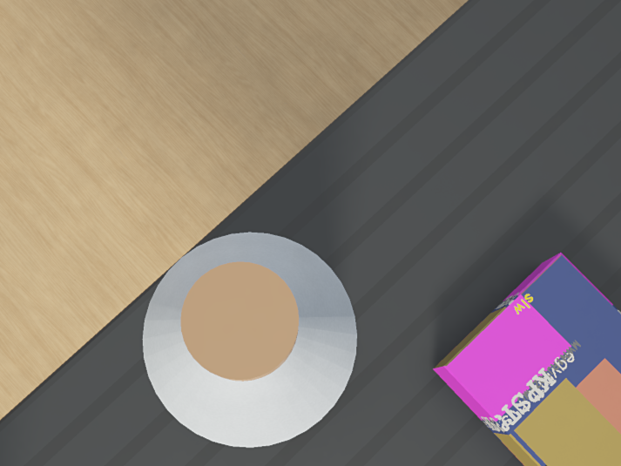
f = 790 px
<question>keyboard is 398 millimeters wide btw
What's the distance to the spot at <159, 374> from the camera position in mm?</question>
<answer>241</answer>
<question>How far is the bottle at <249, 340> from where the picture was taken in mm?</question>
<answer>199</answer>
